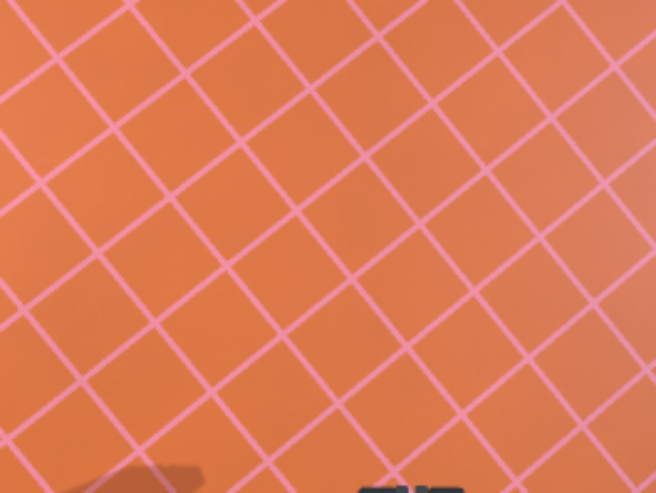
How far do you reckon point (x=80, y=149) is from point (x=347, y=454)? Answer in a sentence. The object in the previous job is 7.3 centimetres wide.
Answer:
The distance is about 10.3 centimetres.
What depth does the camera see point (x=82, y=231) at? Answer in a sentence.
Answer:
I'd estimate 19 centimetres.
